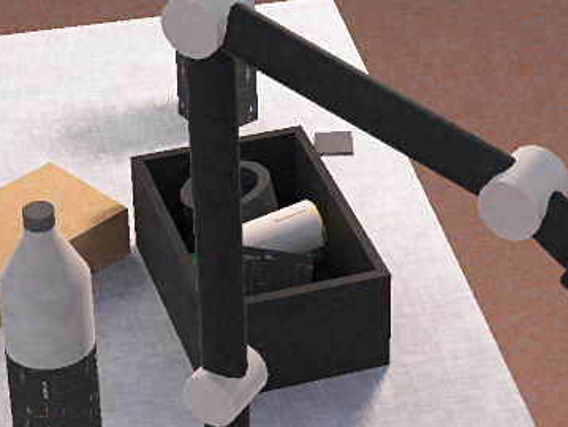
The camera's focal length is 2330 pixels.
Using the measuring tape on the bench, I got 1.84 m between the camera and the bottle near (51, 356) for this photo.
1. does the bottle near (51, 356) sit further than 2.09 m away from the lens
nope
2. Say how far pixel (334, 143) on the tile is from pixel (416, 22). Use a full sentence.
From pixel (334, 143) on the tile to pixel (416, 22) it is 1.5 m.
